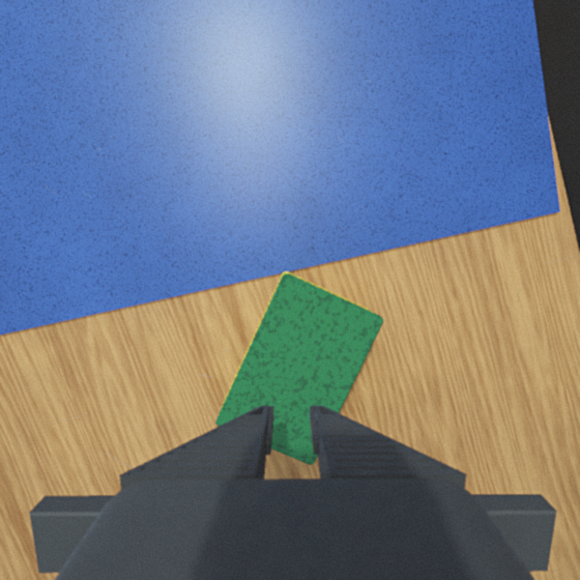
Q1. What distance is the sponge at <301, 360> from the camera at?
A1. 182 millimeters

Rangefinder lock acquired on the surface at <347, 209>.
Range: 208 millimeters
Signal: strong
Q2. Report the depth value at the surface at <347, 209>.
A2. 208 millimeters

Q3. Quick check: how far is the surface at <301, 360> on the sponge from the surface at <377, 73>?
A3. 182 millimeters

